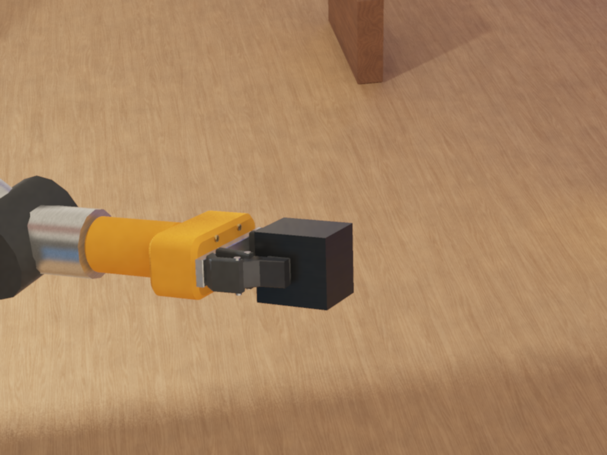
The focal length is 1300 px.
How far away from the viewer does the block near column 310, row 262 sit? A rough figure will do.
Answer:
The block near column 310, row 262 sits about 86 cm away.
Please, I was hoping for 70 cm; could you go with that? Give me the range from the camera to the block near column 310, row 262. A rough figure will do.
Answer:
Its depth is about 86 cm.
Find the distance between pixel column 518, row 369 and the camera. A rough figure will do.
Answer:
Depth: 230 cm.
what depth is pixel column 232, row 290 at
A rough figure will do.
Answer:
About 86 cm from the camera.
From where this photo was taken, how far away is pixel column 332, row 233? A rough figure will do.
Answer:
Roughly 86 cm from the viewpoint.
